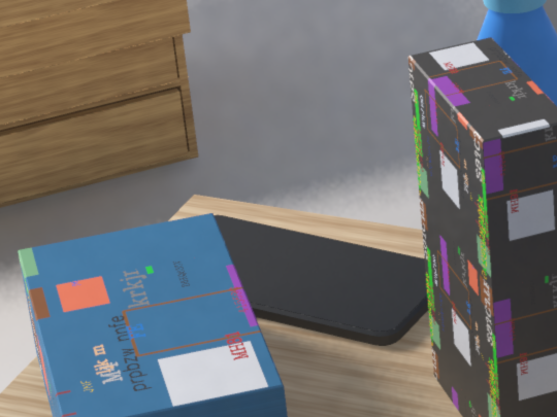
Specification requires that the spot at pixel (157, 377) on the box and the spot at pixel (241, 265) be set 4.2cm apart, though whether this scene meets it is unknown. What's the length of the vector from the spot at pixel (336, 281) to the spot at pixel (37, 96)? It comes to 183cm.
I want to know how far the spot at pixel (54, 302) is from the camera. The depth is 116cm.
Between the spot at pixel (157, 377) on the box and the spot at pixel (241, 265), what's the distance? About 19cm, straight-line.
